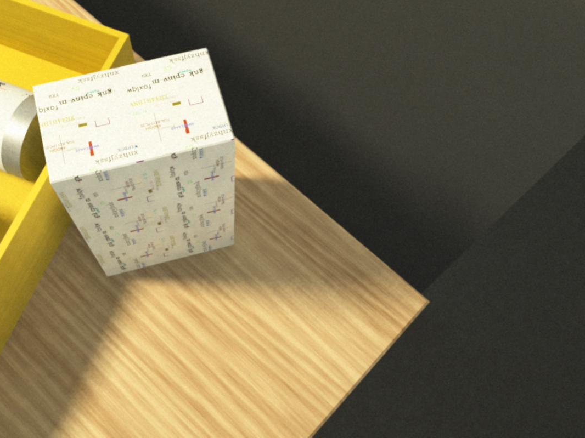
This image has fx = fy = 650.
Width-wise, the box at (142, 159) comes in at 10 centimetres.
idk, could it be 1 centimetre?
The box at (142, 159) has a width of 10 centimetres.
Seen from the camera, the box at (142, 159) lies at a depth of 33 centimetres.
